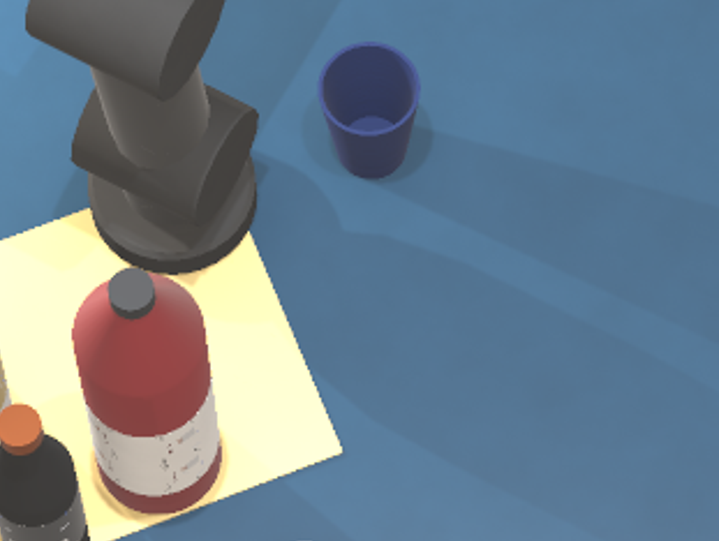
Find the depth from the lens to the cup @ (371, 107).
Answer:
3.56 meters.
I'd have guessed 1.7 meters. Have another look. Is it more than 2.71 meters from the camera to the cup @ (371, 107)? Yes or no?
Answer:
Yes.
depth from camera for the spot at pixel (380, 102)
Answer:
3.55 meters.
